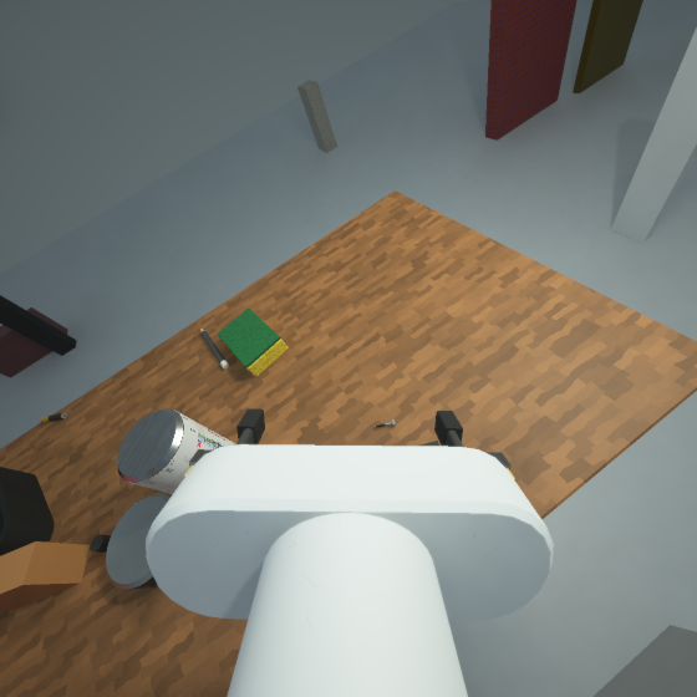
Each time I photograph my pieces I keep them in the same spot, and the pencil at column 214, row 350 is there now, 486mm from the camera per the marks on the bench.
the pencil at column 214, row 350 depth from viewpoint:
486mm
